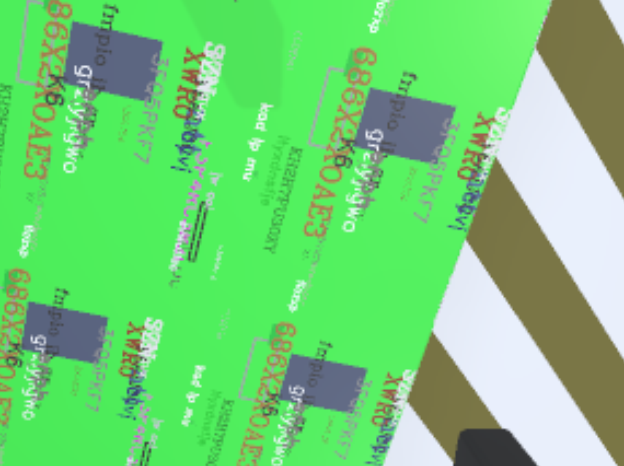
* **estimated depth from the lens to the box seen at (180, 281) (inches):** 4.8
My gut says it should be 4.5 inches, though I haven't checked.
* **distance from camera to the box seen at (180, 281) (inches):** 4.8
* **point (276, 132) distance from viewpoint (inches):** 4.6
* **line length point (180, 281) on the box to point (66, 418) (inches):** 1.5
